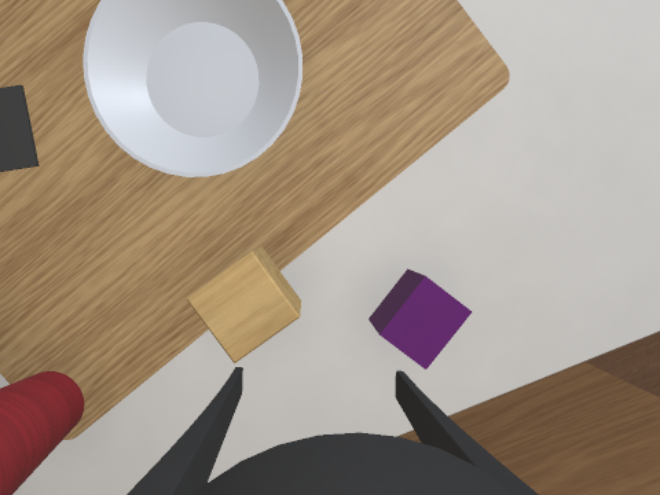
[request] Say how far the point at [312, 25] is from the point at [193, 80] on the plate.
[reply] 98 mm
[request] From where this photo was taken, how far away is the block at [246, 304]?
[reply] 202 mm
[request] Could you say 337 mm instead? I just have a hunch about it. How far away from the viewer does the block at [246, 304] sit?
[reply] 202 mm
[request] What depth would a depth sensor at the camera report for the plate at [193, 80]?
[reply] 237 mm
